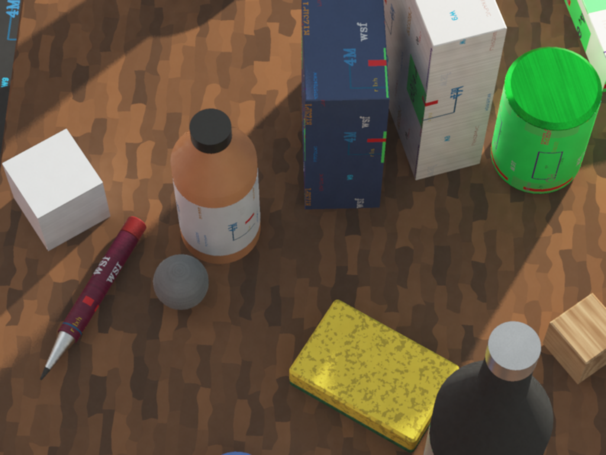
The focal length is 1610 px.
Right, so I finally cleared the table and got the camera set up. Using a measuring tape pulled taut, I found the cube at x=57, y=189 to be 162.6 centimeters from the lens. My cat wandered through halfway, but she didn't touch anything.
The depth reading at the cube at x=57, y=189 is 162.6 centimeters.
